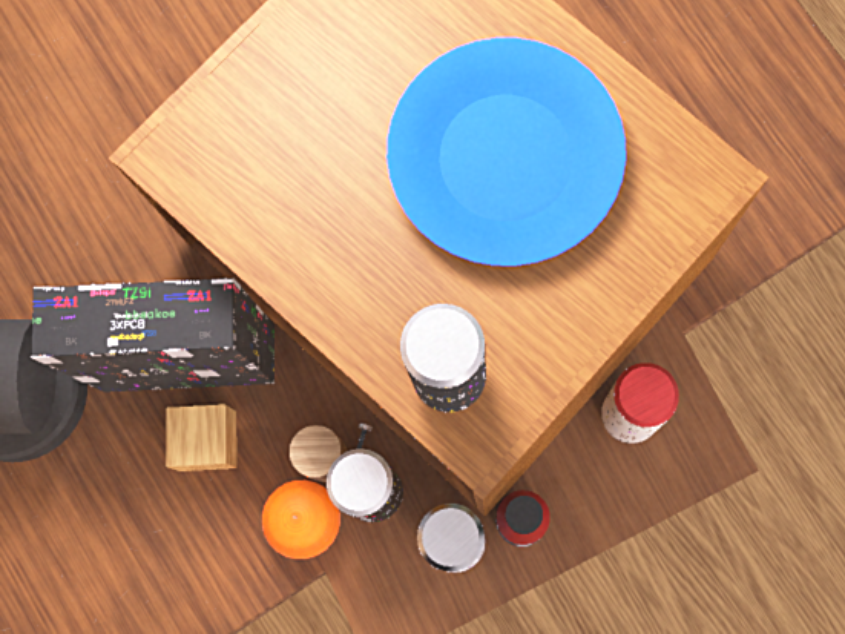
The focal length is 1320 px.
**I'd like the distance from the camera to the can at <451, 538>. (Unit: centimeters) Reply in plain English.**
Roughly 104.2 cm.

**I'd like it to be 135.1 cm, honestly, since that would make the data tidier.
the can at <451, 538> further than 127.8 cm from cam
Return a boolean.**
False

